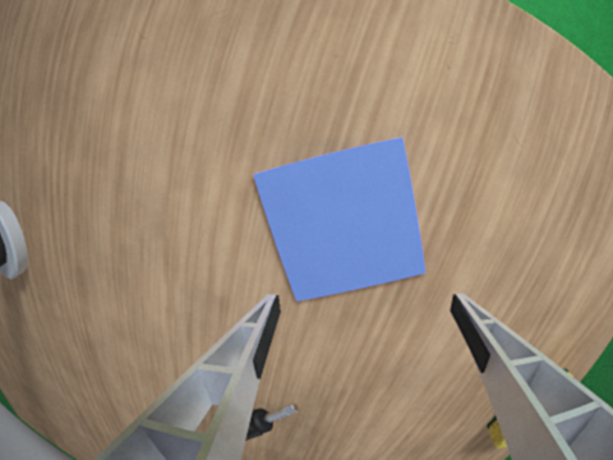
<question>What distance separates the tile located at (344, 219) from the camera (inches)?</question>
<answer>Approximately 7.6 inches</answer>
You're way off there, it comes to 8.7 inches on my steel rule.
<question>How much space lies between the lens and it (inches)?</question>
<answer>8.7 inches</answer>
